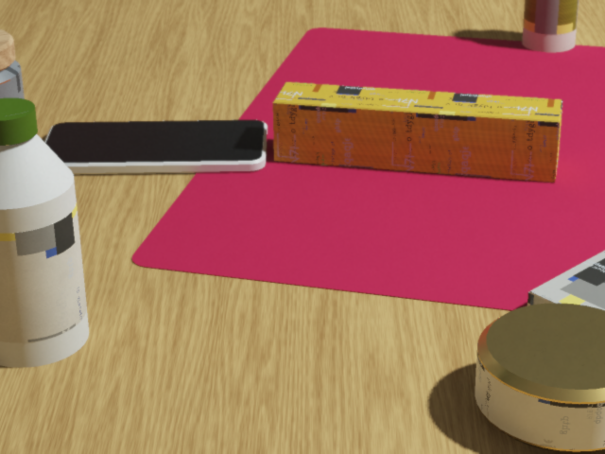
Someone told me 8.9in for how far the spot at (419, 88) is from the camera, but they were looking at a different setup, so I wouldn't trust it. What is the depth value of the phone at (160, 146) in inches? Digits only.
36.6
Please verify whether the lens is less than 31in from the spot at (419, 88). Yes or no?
no
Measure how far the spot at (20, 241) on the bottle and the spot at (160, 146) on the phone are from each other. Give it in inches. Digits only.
10.7
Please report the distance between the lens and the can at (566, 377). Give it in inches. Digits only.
24.6
